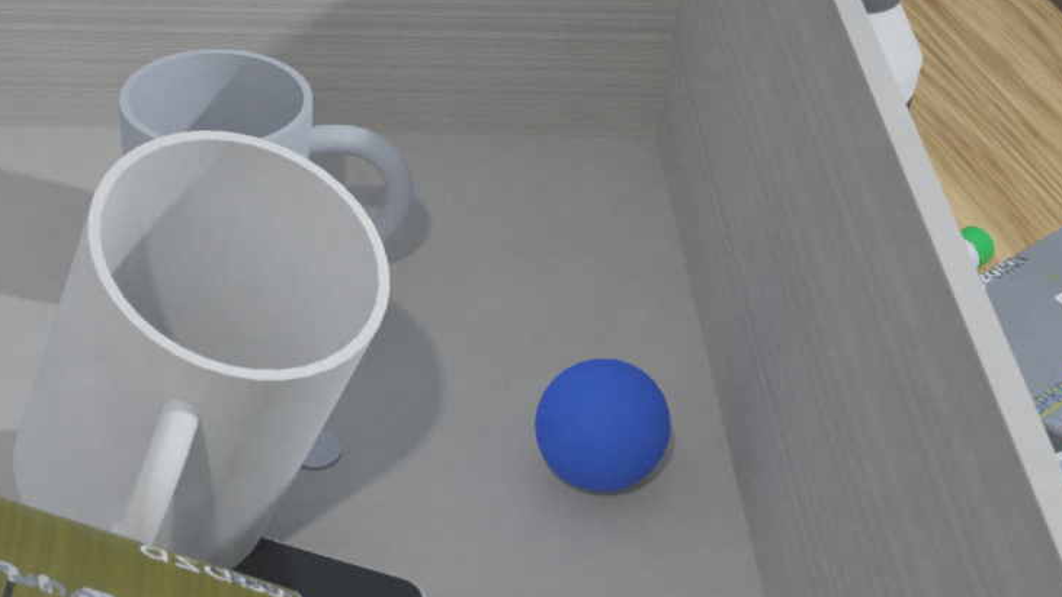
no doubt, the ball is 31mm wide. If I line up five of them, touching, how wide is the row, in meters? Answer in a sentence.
That comes to 0.155m.
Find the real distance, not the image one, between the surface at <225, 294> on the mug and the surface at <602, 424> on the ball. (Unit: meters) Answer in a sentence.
A string stretched from the surface at <225, 294> on the mug to the surface at <602, 424> on the ball would measure 0.092m.
